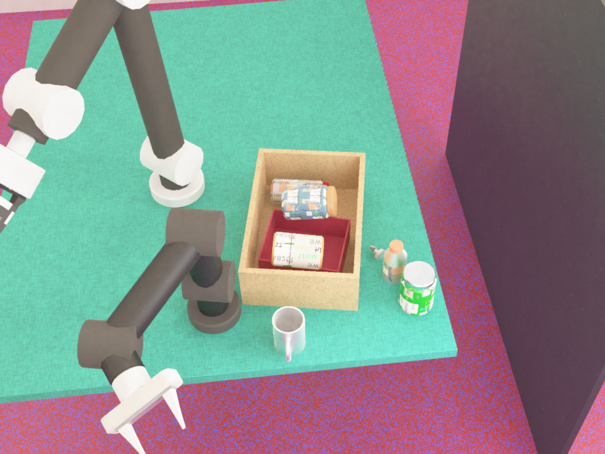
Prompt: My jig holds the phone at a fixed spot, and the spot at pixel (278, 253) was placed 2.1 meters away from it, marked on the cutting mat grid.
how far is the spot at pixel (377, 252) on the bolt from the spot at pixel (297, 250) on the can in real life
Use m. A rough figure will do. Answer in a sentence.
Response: A string stretched from the spot at pixel (297, 250) on the can to the spot at pixel (377, 252) on the bolt would measure 0.3 meters.

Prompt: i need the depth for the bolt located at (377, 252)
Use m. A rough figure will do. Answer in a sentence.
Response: Measured from the camera, the bolt located at (377, 252) is 2.3 meters away.

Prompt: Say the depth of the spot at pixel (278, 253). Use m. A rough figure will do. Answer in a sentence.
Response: Along the camera's viewing axis, the spot at pixel (278, 253) is 2.1 meters out.

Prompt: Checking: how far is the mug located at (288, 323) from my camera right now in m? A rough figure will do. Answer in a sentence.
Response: The mug located at (288, 323) has a depth from the camera of 2.1 meters.

